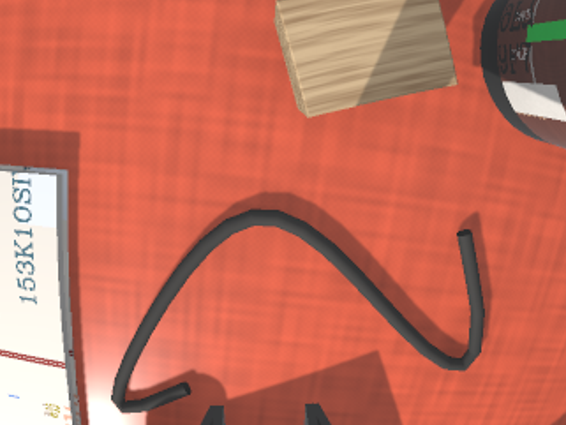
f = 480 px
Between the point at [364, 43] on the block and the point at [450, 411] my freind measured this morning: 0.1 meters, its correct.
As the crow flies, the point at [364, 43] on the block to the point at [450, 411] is 0.1 meters.
